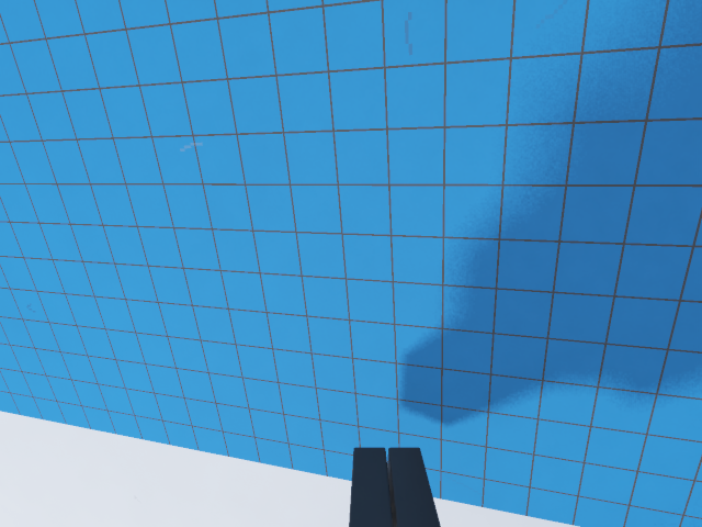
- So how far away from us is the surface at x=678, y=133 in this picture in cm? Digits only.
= 8
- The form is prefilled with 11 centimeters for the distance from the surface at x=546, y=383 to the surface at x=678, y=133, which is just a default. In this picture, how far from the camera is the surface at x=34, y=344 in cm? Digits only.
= 15.8
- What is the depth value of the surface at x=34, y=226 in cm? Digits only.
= 13.5
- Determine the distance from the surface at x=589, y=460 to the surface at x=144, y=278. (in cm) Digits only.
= 12.7
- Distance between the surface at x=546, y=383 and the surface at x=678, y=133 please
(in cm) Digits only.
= 5.9
